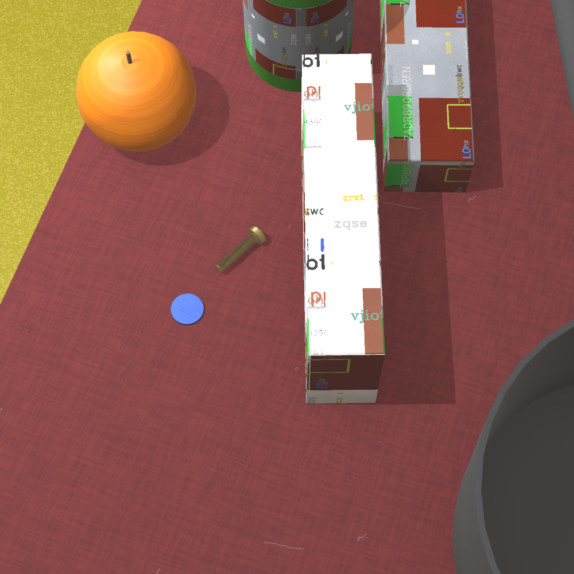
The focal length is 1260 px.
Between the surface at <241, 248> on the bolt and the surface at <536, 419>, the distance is 0.2 metres.
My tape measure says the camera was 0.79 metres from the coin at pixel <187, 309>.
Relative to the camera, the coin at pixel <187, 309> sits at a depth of 0.79 metres.
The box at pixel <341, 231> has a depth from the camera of 0.71 metres.
